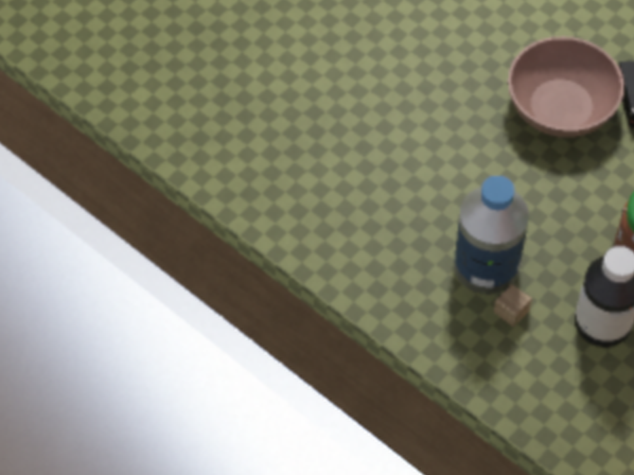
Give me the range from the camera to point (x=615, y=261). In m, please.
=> About 1.48 m.
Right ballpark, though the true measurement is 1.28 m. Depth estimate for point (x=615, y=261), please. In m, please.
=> 1.28 m.
